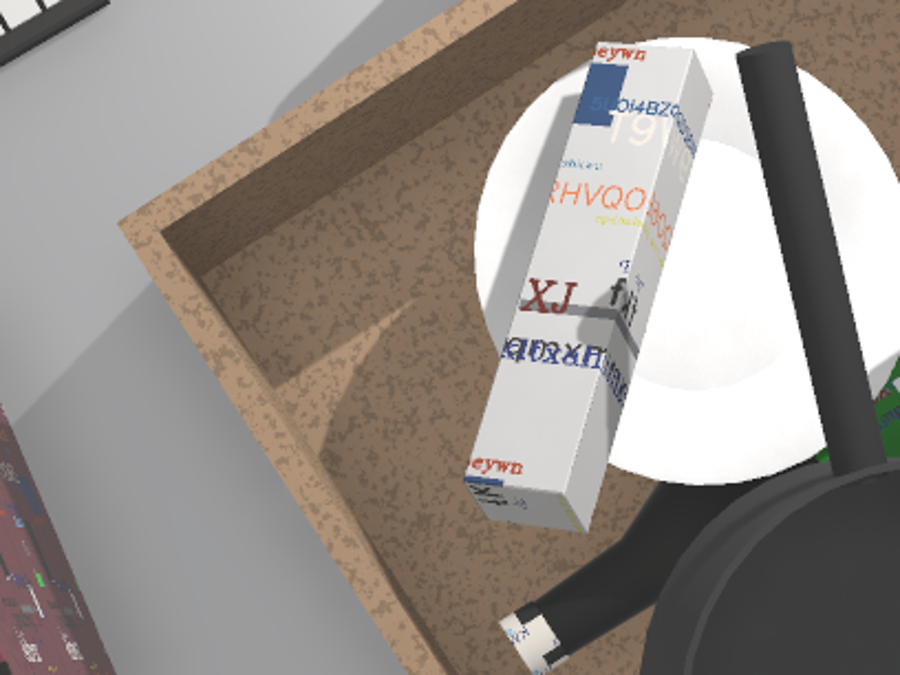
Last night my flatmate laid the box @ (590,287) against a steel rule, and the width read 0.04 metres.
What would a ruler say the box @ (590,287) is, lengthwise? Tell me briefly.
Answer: 0.16 metres end to end.
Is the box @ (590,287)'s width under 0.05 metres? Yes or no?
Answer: Yes
